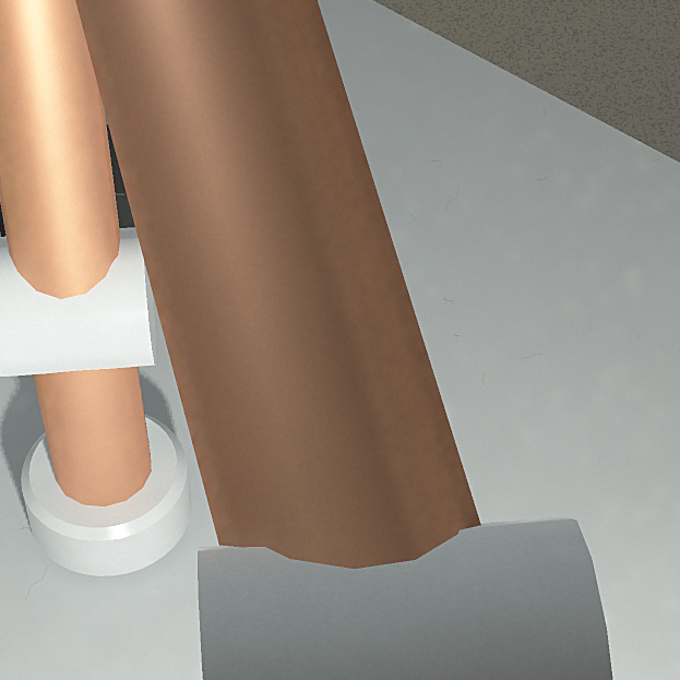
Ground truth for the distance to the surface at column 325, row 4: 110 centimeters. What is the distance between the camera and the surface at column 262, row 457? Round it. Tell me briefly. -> The camera is 30 centimeters from the surface at column 262, row 457.
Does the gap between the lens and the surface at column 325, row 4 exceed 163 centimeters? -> No
